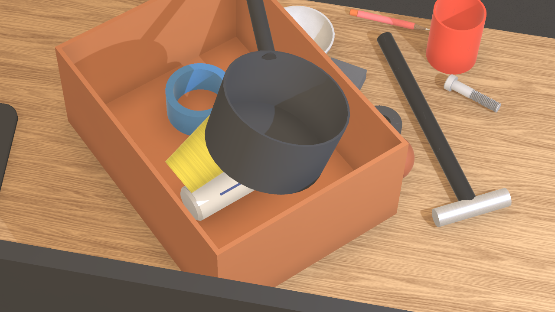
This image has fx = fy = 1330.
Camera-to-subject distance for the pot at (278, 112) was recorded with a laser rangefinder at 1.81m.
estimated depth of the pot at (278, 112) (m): 1.81
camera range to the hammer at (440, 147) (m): 1.92
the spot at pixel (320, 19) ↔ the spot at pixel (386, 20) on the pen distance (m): 0.11
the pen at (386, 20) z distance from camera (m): 2.07
